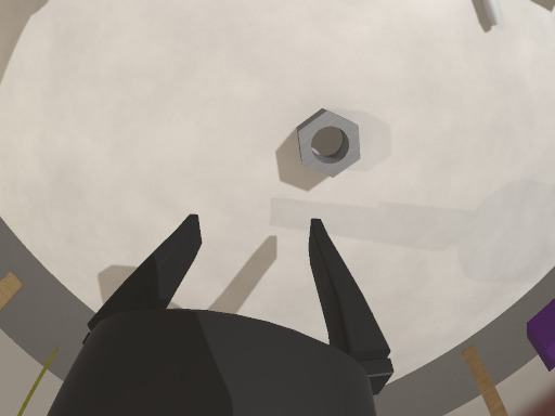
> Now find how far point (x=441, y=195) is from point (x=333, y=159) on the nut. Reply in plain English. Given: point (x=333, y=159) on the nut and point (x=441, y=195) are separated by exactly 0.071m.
The Euclidean distance from point (x=333, y=159) on the nut to point (x=441, y=195) measures 0.071m.
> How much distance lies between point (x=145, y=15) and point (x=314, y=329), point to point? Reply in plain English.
The 3D distance between point (x=145, y=15) and point (x=314, y=329) comes to 0.218m.
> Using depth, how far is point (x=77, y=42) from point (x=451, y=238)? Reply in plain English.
The distance from point (x=77, y=42) to point (x=451, y=238) is 0.247m.
